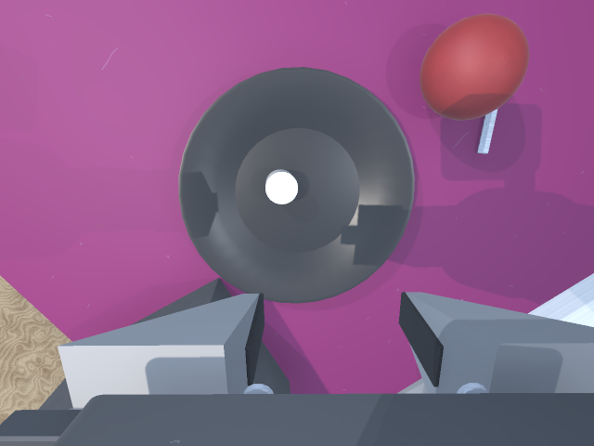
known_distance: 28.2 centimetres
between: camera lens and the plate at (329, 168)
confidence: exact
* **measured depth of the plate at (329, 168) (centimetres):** 28.2
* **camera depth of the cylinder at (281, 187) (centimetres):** 25.6
